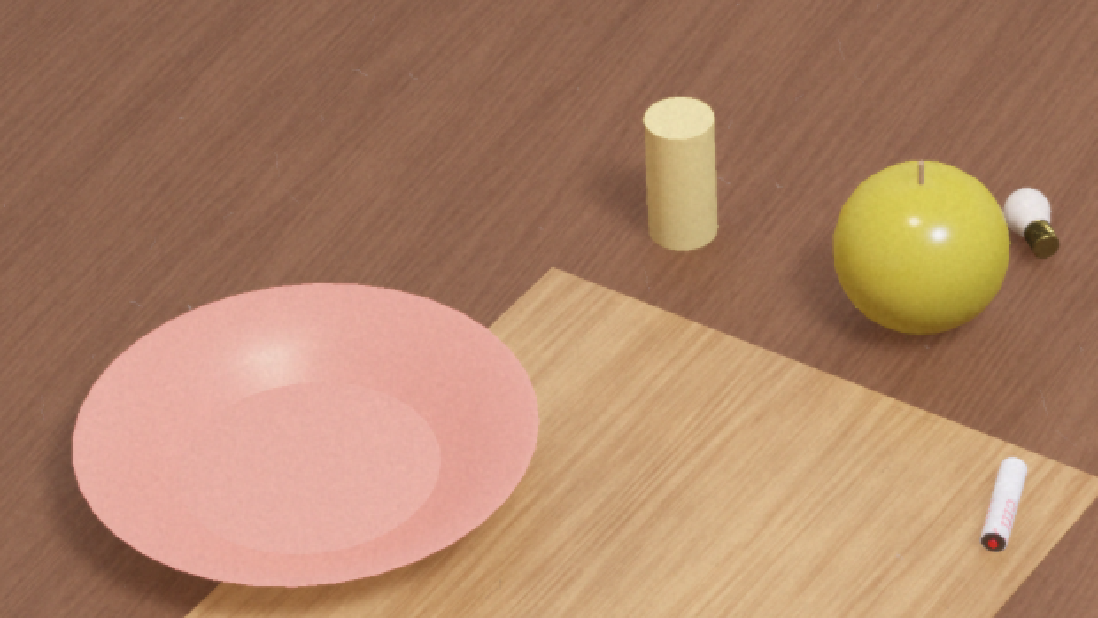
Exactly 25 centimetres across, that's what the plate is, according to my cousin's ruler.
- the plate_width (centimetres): 25
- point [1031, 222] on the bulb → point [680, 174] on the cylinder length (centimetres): 20
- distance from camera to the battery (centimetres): 253
